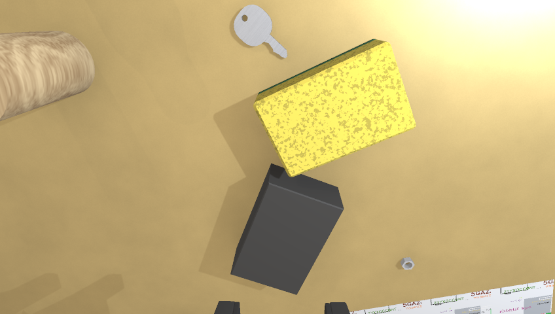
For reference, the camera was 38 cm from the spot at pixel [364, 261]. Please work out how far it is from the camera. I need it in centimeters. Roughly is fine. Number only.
38
